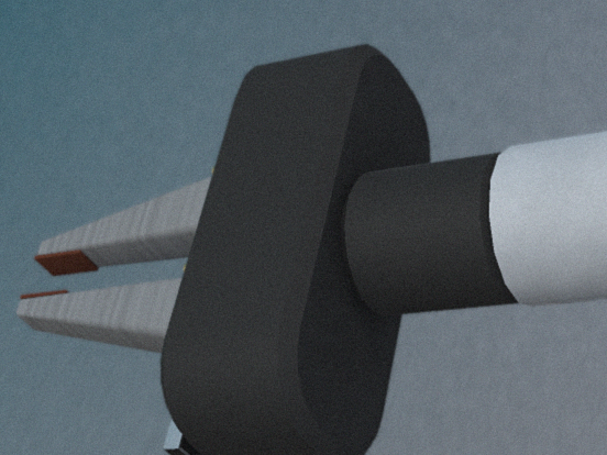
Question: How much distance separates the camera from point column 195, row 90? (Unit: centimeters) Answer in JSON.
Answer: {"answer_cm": 240.8}

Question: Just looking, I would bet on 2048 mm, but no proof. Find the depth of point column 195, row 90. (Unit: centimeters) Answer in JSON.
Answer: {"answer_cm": 240.8}

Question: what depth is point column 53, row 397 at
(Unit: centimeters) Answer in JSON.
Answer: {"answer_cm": 193.8}

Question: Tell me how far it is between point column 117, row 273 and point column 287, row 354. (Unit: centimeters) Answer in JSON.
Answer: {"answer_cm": 176.3}

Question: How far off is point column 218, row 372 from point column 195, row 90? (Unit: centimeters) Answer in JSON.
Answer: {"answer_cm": 206.1}

